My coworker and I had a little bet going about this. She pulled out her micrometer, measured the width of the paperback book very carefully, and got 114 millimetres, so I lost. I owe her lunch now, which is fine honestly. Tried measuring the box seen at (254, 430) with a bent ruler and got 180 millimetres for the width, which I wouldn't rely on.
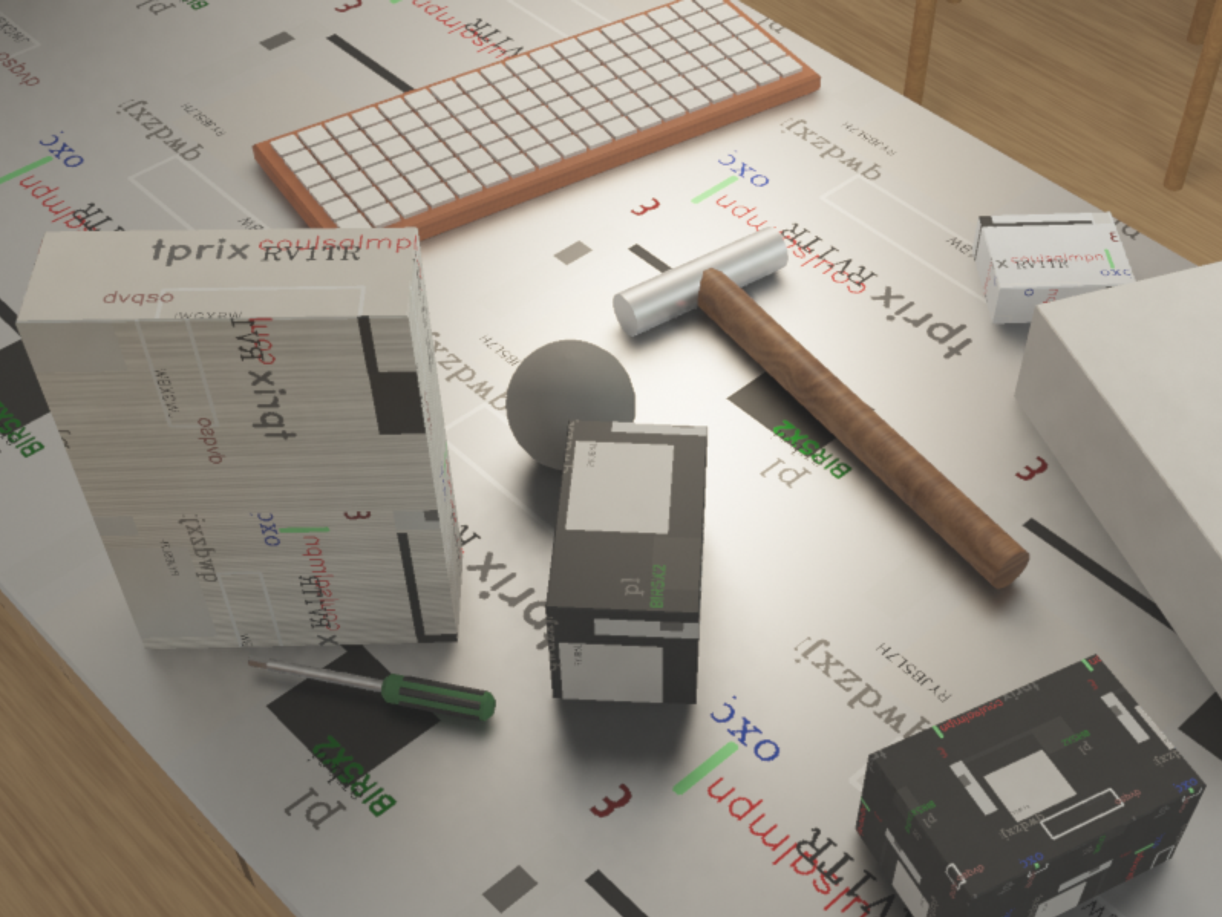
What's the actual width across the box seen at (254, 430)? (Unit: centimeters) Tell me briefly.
The physical width of the box seen at (254, 430) comes out to 16 cm.
